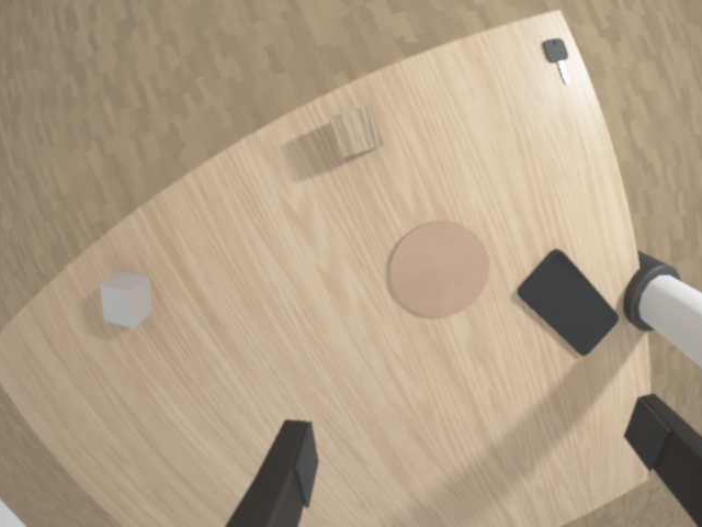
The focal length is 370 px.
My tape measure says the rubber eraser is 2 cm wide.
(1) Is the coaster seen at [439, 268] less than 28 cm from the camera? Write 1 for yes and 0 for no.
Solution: 0
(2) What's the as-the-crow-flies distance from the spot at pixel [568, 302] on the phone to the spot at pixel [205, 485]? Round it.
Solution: That's roughly 59 cm.
